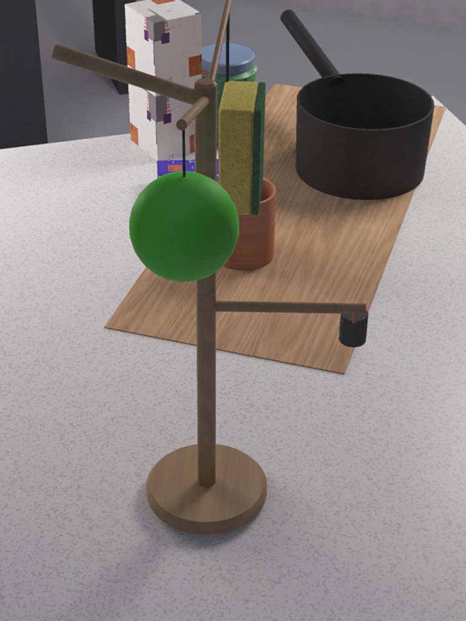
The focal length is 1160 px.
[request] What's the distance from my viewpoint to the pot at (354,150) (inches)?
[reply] Roughly 54.3 inches
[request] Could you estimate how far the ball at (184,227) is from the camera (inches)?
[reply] Roughly 26.3 inches
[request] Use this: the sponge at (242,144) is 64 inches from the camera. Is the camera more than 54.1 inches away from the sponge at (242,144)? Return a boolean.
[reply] True
